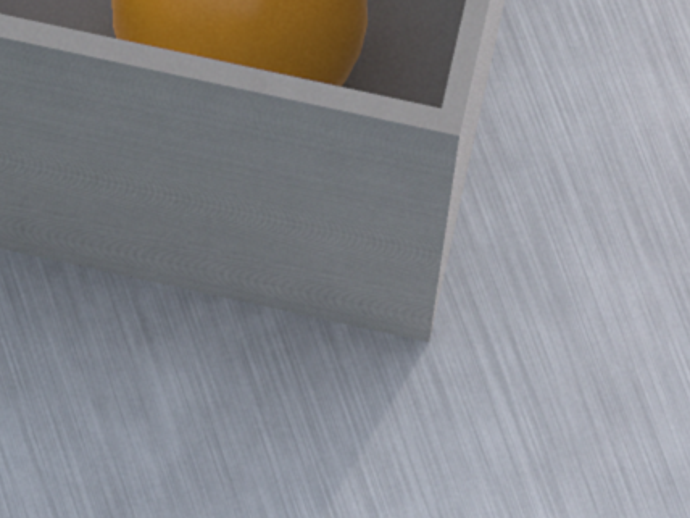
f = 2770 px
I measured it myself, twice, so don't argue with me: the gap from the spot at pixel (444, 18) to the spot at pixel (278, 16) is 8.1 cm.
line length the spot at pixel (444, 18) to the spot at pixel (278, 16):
8.1 cm
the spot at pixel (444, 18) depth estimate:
78.2 cm
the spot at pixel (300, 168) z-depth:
60.6 cm
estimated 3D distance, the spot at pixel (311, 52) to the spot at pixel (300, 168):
12.1 cm
